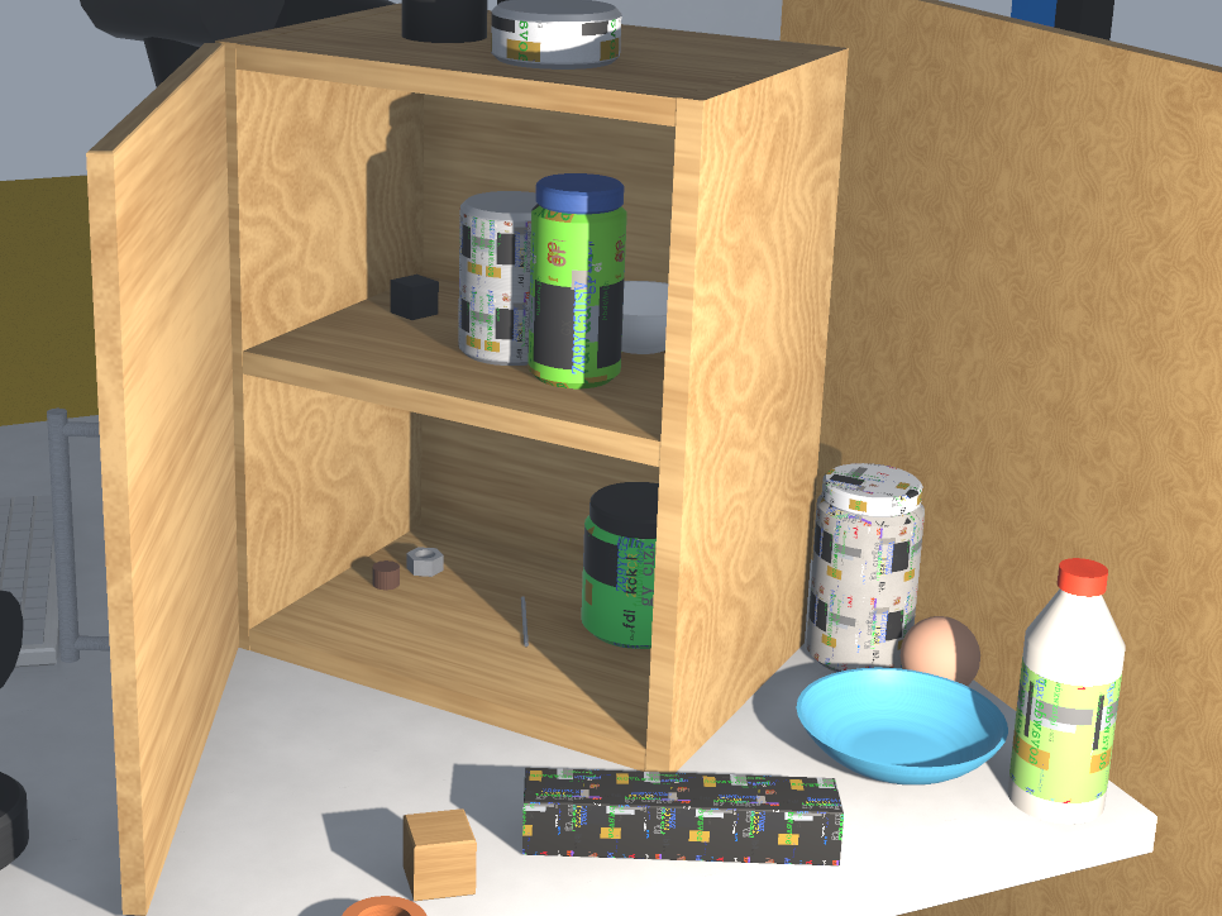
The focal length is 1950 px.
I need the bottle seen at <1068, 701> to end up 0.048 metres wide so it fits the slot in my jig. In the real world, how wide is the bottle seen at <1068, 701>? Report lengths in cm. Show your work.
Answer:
Depth ≈ 123.6 cm
Endpoints: (1020, 685), (1118, 696)
Apparent span = √((1118 − 1020)² + (696 − 685)²) = 99 px
Actual span = depth × apparent span / focal length = 123.6 × 99 / 1950 = 6.3 cm
